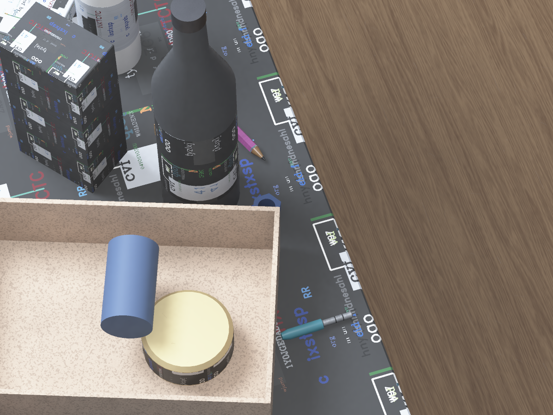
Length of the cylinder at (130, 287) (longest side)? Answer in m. Approximately 0.09 metres
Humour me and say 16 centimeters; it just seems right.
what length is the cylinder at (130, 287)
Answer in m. Approximately 0.09 metres
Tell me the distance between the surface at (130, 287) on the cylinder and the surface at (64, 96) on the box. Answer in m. Approximately 0.18 metres
